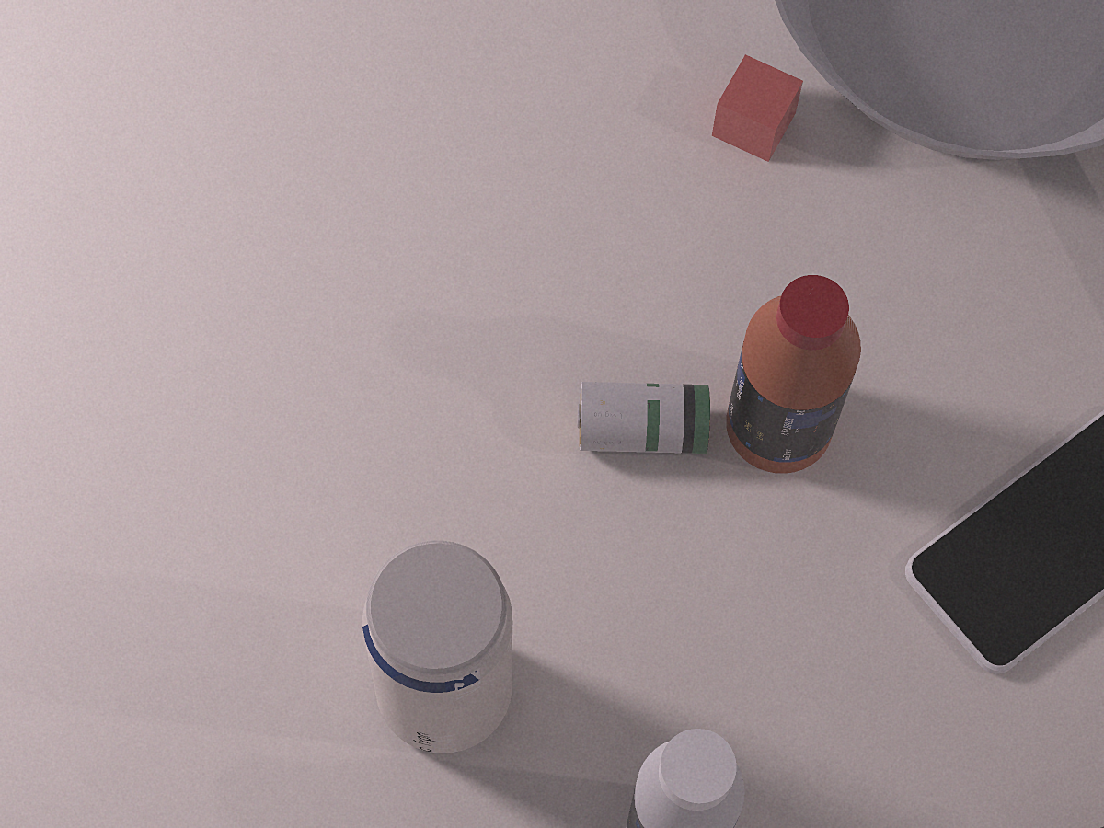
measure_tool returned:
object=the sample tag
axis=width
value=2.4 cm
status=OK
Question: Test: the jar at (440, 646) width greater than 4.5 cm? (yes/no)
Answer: Yes.

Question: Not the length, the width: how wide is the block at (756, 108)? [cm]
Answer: 3.7 cm.

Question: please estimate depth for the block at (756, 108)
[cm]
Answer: 112.6 cm.

